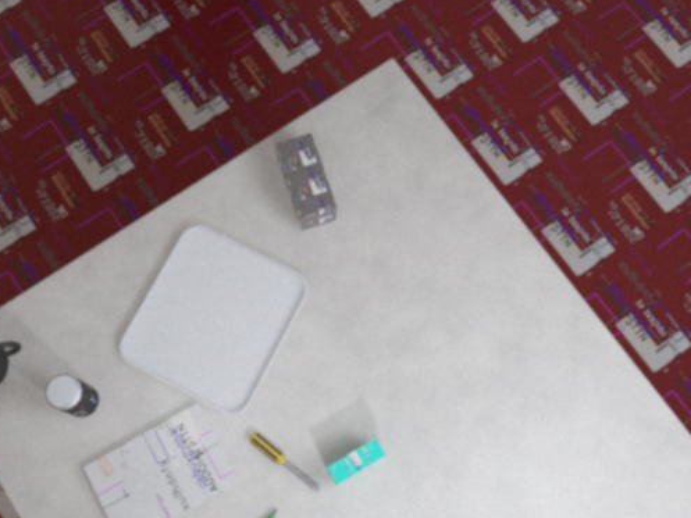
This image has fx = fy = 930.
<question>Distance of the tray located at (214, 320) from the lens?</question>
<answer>5 ft.</answer>
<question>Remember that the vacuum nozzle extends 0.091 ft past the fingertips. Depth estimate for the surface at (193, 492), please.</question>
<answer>4.7 ft.</answer>
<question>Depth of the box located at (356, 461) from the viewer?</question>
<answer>4.6 ft.</answer>
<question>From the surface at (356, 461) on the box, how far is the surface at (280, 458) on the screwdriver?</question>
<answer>0.4 ft.</answer>
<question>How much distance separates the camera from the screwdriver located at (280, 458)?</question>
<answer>4.8 ft.</answer>
